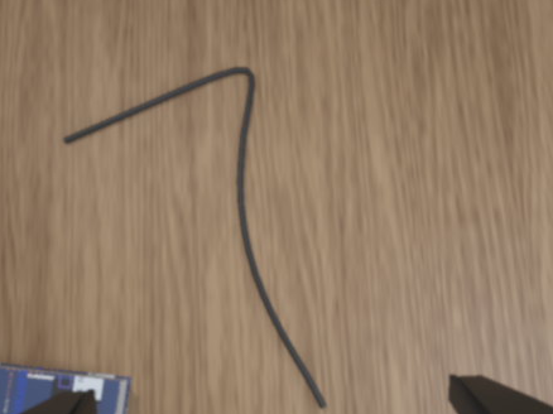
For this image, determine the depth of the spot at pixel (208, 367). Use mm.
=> about 334 millimeters
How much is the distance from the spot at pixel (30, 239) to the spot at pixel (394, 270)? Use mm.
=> about 240 millimeters
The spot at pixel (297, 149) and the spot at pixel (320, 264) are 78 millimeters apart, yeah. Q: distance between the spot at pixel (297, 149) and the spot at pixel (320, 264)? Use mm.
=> 78 millimeters
